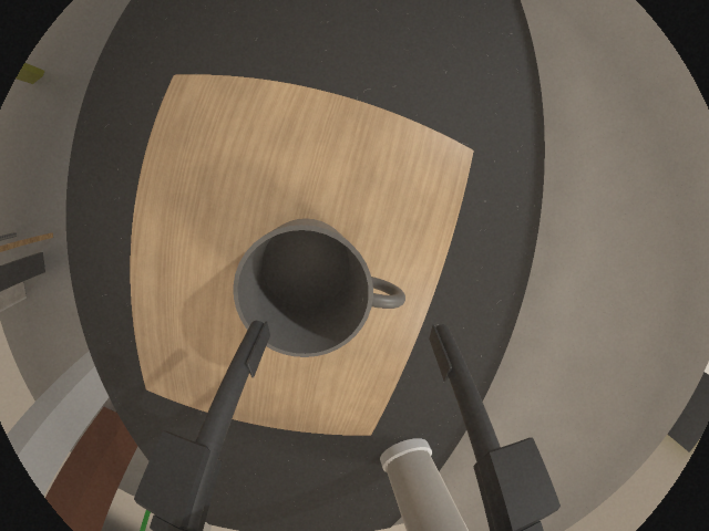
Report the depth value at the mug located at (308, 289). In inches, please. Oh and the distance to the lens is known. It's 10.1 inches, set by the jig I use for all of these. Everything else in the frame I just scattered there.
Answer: 10.1
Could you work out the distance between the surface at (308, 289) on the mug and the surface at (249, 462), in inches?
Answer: 15.6
